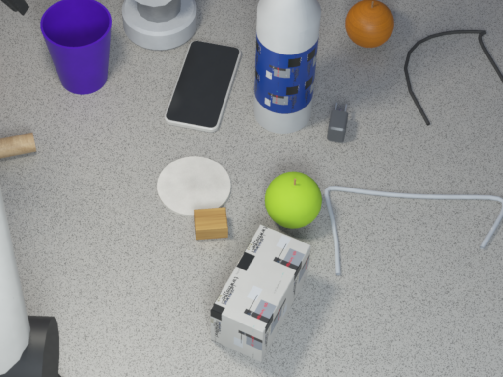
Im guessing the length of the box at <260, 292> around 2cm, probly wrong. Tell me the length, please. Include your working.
Depth ≈ 128.5 cm
Endpoints: (229, 347), (289, 236)
Apparent span = sqrt((289 - 229)^2 + (347 - 236)^2) = 126 px
Focal length ≈ 1130 px
Real span = depth * apparent span / focal length = 128.5 * 126 / 1130 = 14.3 cm
